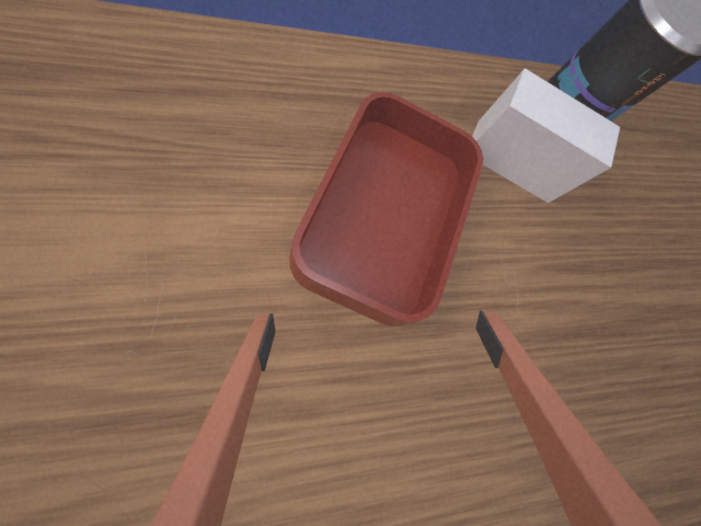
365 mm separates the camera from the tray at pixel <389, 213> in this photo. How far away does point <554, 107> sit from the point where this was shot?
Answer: That's 348 mm.
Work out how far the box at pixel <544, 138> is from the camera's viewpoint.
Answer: The depth is 350 mm.
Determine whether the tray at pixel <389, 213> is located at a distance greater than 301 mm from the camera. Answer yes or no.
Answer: Yes
